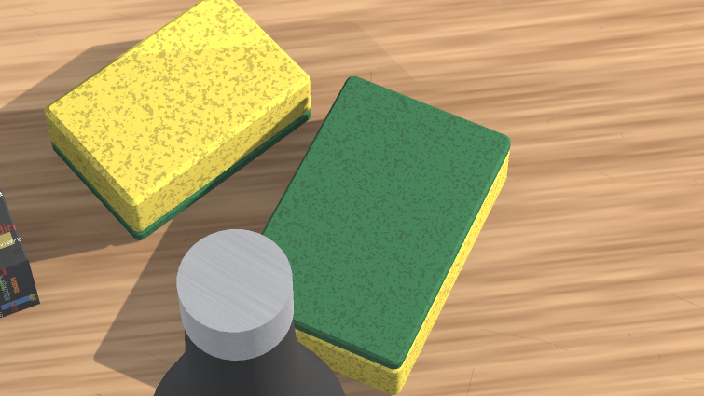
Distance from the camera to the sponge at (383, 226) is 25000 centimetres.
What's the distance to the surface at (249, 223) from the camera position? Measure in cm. 85.2 centimetres
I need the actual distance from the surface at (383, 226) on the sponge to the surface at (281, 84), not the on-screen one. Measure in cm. 7.2 centimetres
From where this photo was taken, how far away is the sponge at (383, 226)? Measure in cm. It looks closer to 81.8 centimetres, so I'd double-check that 25000 centimetres.
